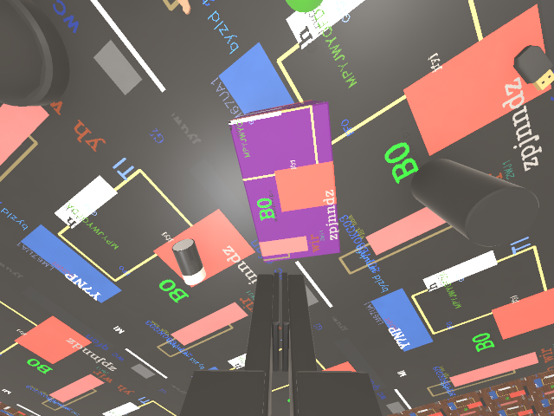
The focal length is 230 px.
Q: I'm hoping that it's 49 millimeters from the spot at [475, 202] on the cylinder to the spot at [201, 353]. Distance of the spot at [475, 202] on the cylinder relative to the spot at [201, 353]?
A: 414 millimeters
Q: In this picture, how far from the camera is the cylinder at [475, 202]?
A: 167 millimeters
